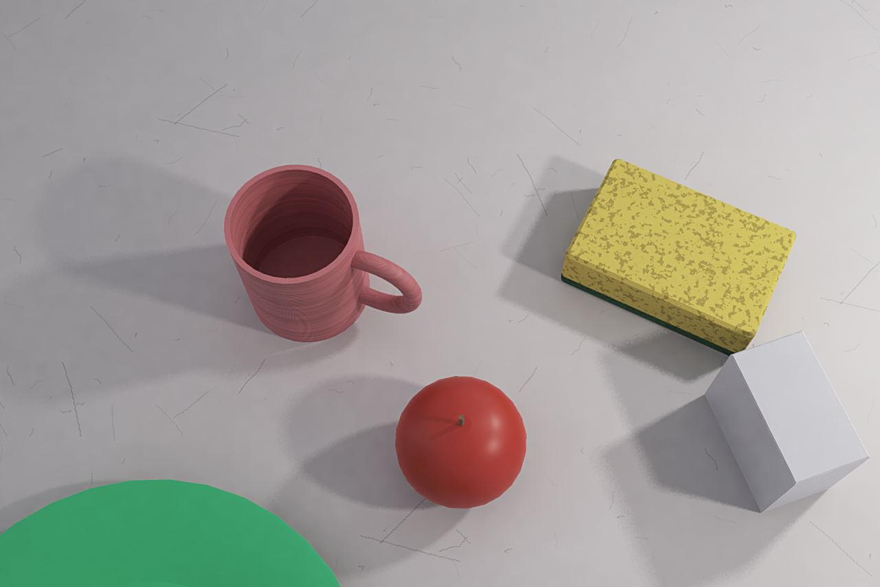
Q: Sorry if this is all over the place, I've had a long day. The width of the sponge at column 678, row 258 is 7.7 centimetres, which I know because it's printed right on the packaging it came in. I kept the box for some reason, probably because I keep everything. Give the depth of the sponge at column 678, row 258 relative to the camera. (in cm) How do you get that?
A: Physical span ≈ 7.7 cm (as stated)
Opposite edges: (649, 319), (703, 193)
Apparent span = √((703 − 649)² + (319 − 193)²) = 137 px
Focal length ≈ 1050 px
Distance from the camera = focal length × physical span ÷ apparent span = 1050 × 7.7 ÷ 137 = 59.0 cm
